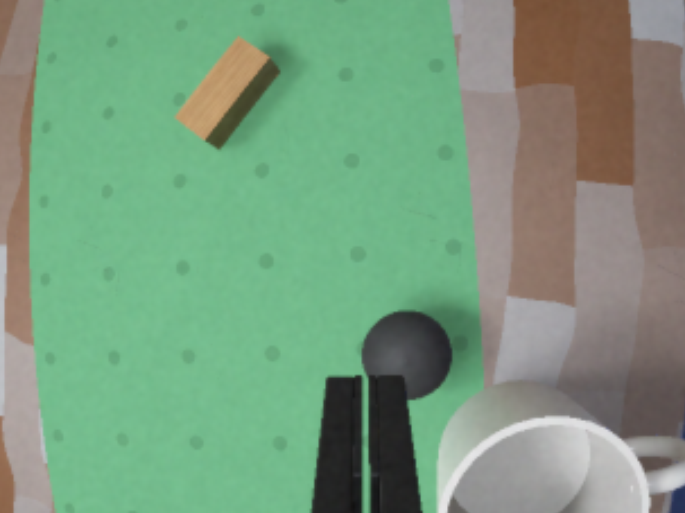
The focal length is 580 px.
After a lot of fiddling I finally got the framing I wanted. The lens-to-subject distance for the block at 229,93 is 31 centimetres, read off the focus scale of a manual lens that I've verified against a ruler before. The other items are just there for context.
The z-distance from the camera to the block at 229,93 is 31 centimetres.
